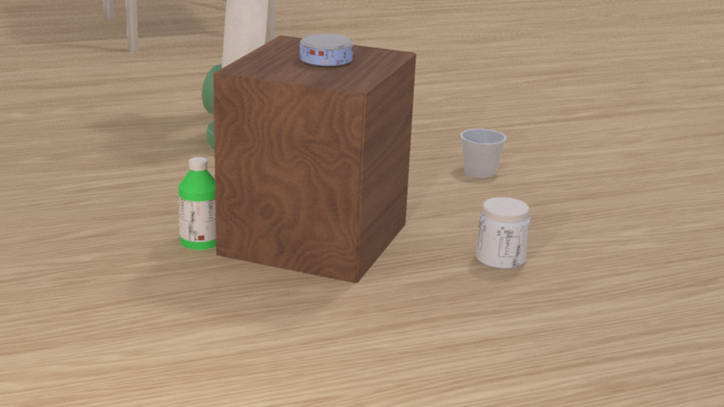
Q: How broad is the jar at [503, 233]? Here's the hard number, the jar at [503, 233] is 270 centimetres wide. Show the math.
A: 270 centimetres can't be right, so I'll go by the picture.
Depth ~ 181.4 cm
Endpoints: (478, 230), (528, 235)
Size in pixels = sqrt((528 - 478)**2 + (235 - 230)**2) = 50 px
Focal length ~ 1110 px
Actual size = depth * size in pixels / focal length = 181.4 * 50 / 1110 = 8.2 cm
